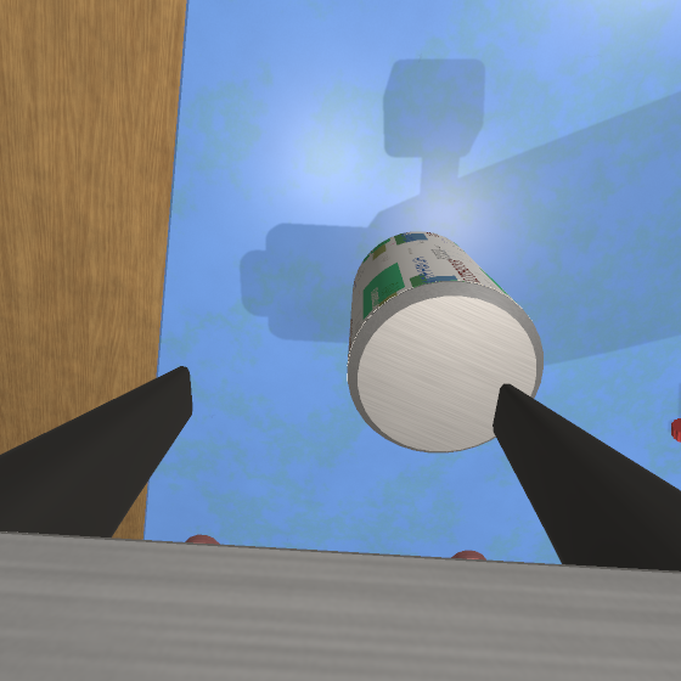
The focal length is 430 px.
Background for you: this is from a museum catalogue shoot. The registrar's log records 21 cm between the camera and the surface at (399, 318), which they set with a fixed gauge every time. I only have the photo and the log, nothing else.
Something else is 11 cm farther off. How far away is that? 32 cm
